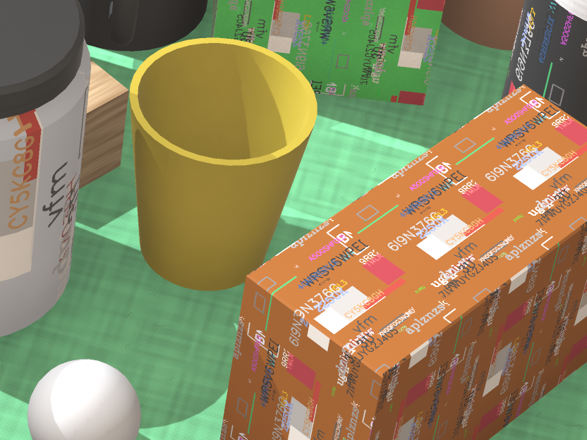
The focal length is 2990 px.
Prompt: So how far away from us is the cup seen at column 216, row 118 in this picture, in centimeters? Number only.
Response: 113.8

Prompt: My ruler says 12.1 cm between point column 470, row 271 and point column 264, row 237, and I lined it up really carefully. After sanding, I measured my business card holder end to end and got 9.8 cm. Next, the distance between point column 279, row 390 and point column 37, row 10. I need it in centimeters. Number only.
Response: 15.6

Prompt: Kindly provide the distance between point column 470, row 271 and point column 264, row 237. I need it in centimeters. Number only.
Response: 12.1

